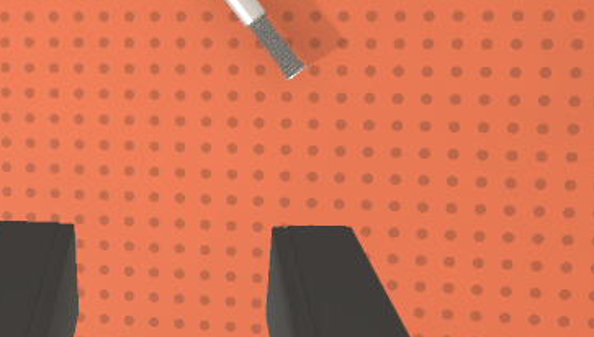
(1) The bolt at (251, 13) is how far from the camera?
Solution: About 10.2 inches
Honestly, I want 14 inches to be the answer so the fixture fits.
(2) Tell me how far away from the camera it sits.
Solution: About 10.2 inches
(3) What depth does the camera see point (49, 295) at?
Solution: About 2.9 inches
